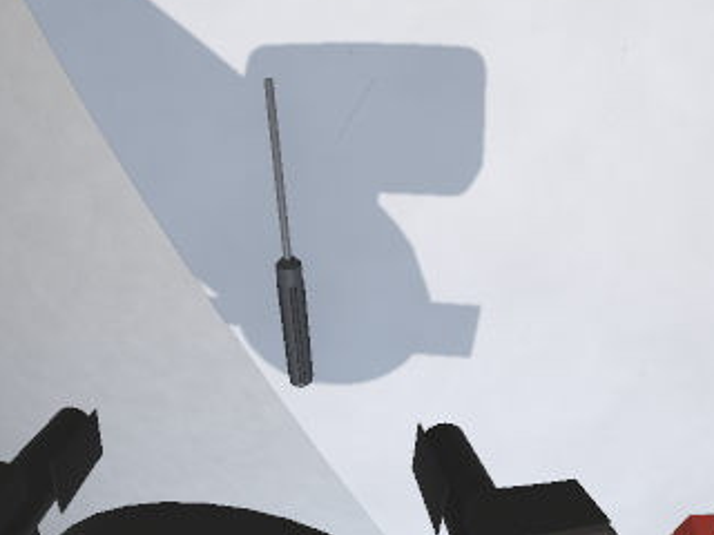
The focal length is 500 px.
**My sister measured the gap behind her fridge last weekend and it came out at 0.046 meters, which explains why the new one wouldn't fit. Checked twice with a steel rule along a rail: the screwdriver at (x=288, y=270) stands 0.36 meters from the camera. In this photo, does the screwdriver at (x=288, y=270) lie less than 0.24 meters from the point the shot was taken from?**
Nope

